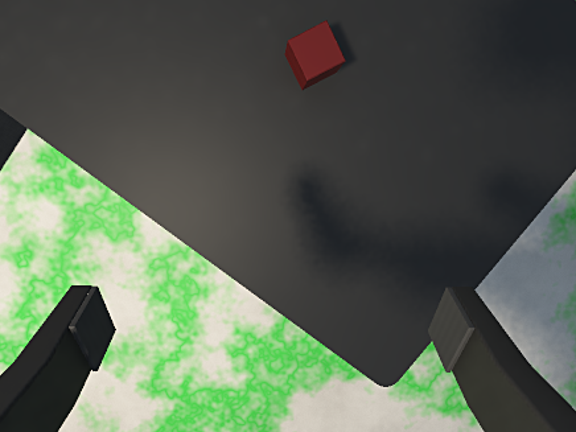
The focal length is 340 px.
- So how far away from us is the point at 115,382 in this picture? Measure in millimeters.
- 318 millimetres
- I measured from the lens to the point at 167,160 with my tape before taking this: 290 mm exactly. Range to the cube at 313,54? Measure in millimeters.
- 256 millimetres
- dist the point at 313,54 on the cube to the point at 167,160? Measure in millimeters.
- 151 millimetres
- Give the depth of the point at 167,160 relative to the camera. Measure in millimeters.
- 290 millimetres
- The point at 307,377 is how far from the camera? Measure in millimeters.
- 330 millimetres
